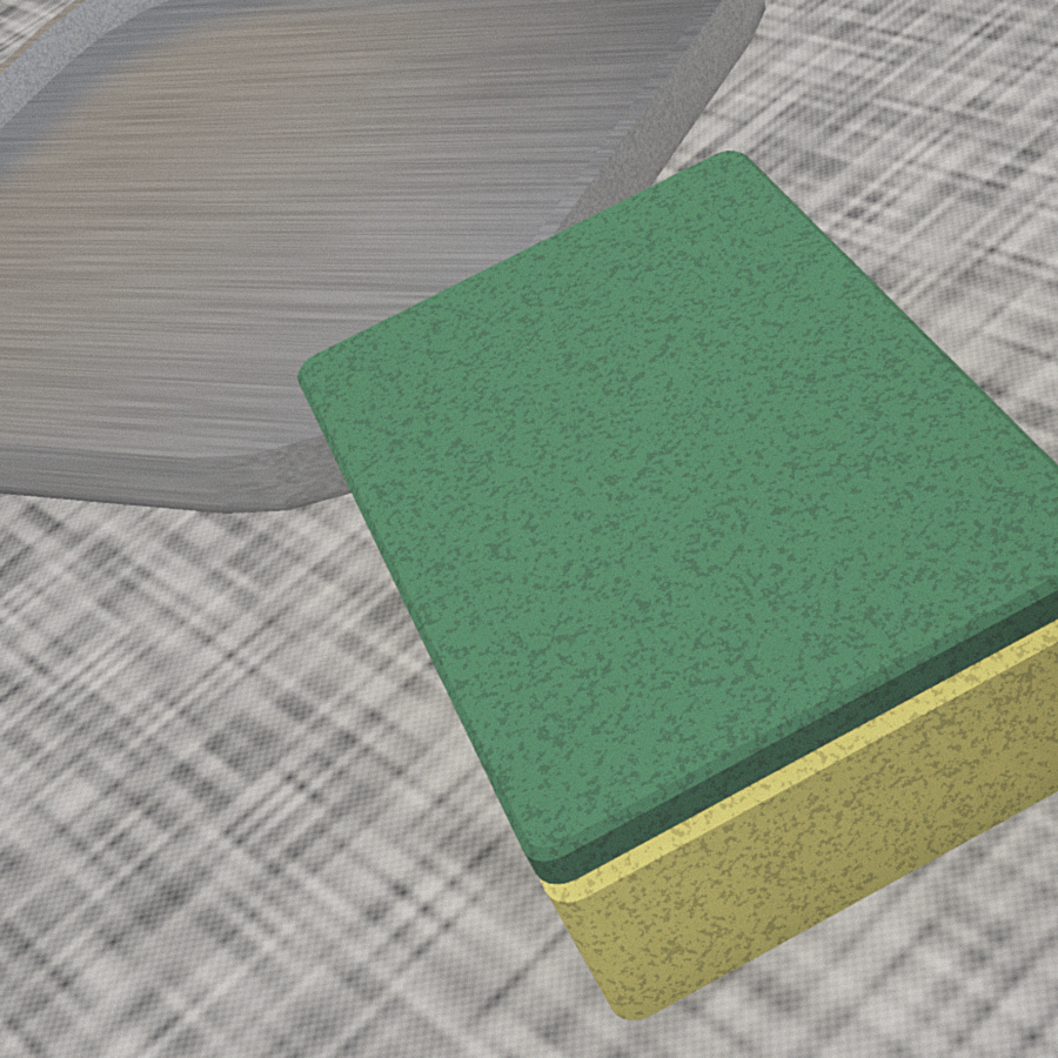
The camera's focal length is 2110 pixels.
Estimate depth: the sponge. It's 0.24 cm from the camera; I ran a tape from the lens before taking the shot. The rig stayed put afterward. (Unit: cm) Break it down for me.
0.24 cm can't be right, so I'll go by the picture.
Actual size ≈ 7.2 cm
Endpoints: (452, 700), (1012, 420)
Size in pixels = √((1012 - 452)² + (700 - 420)²) = 626 px
Distance from the camera = focal length · actual size / size in pixels = 2110 · 7.2 / 626 = 24.3 cm
